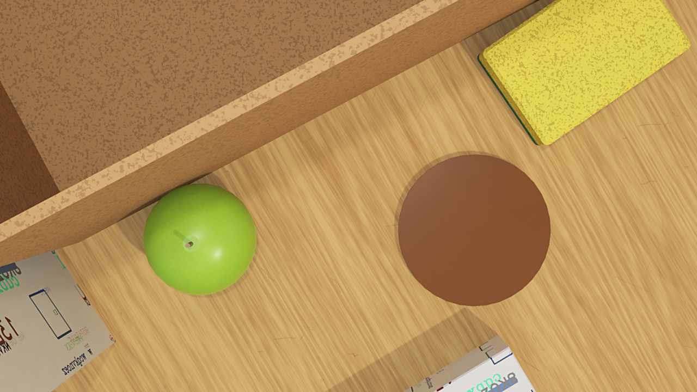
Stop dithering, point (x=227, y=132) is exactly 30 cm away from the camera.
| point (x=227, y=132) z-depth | 30 cm |
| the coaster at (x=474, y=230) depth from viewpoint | 46 cm |
